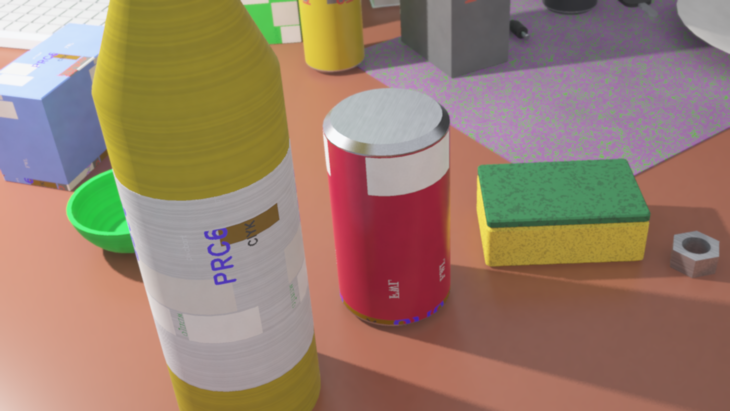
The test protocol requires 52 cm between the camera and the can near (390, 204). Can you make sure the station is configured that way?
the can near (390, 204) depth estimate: 43 cm
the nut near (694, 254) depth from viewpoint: 50 cm
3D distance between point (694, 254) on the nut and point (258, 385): 27 cm
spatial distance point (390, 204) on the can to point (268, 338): 9 cm
